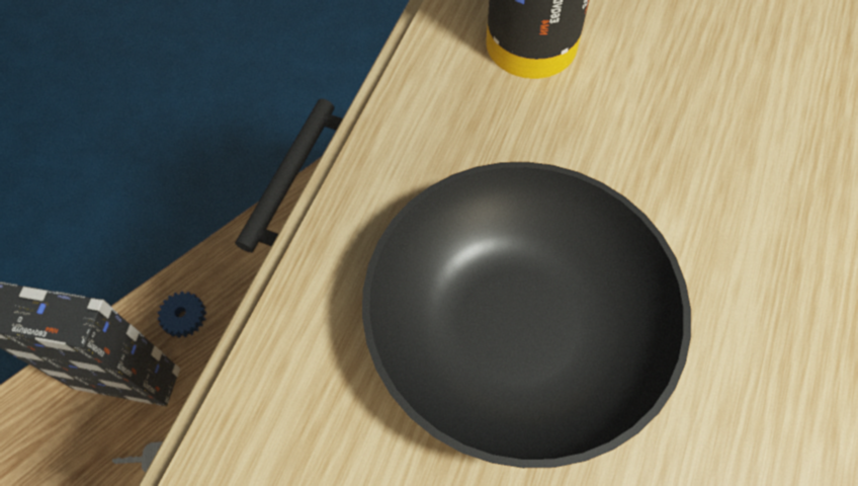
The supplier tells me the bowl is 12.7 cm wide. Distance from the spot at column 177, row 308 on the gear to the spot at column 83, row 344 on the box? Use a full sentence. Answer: The distance from the spot at column 83, row 344 on the box to the spot at column 177, row 308 on the gear is 18.7 cm.
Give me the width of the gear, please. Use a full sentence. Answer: Width-wise, the gear comes in at 4.4 cm.
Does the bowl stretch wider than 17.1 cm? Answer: Nope
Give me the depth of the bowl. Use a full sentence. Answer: Along the camera's viewing axis, the bowl is 31 cm out.
